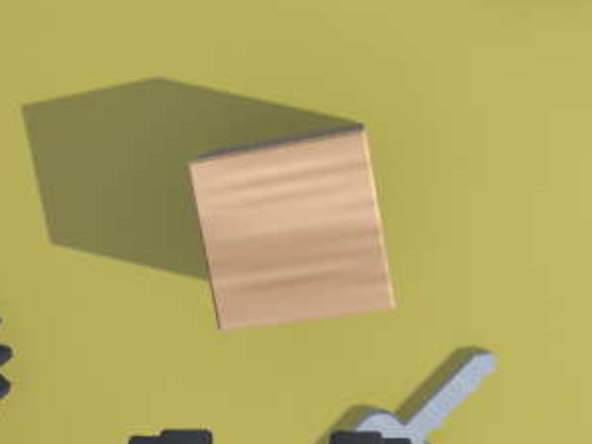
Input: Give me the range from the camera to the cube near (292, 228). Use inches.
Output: 5.7
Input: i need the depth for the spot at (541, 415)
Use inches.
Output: 7.3
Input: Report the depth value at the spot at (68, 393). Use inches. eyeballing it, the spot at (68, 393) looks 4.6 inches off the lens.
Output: 7.6
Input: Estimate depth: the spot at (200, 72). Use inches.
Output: 7
